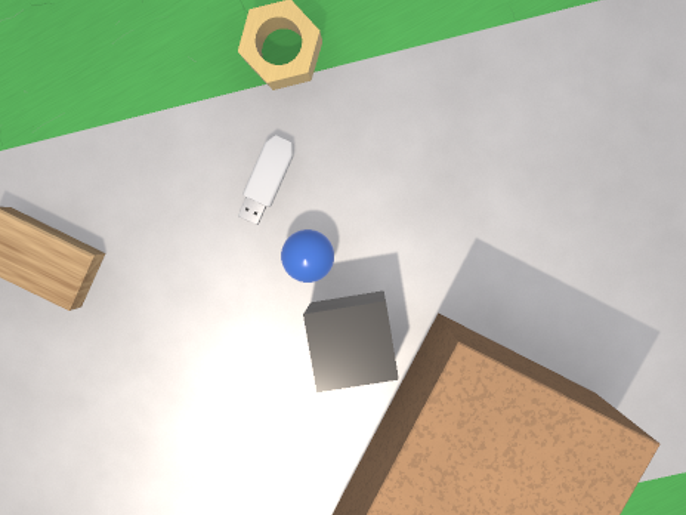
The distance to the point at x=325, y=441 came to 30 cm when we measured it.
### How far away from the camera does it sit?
30 cm

